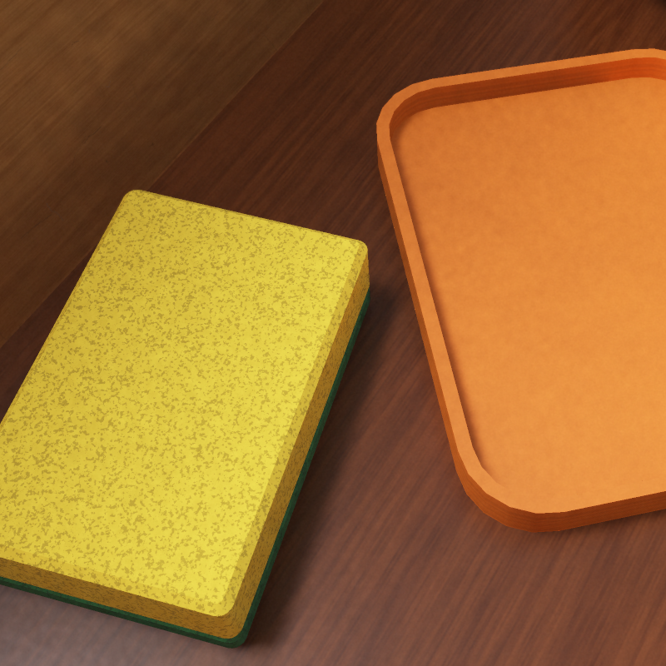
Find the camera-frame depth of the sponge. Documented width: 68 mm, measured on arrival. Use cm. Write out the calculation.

Physical span = 6.8 cm (from the question)
Edges: (35, 360), (310, 461)
Apparent span = sqrt((310 - 35)^2 + (461 - 360)^2) = 293 px
Focal length: about 1120 px
Depth = focal length * physical span / apparent span = 1120 * 6.8 / 293 = 26.0 cm
